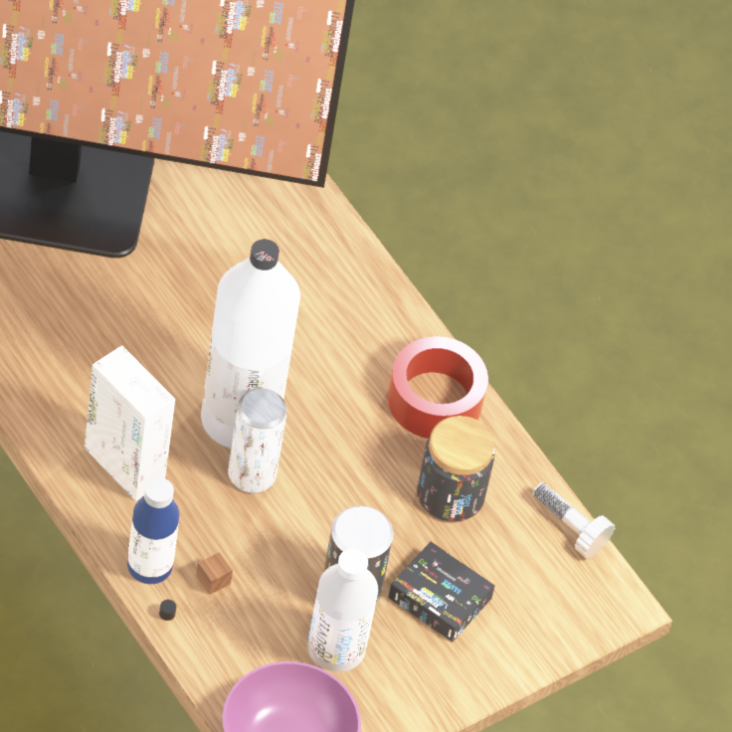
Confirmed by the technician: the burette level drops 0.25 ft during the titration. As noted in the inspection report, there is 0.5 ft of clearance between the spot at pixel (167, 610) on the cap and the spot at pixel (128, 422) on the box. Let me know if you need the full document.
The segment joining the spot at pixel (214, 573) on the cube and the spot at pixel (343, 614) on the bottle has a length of 0.5 ft.
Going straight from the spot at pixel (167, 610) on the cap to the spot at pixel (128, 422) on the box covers 0.5 ft.
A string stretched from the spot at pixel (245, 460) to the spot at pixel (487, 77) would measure 3.7 ft.
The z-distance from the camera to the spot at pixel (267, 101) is 11.6 ft.
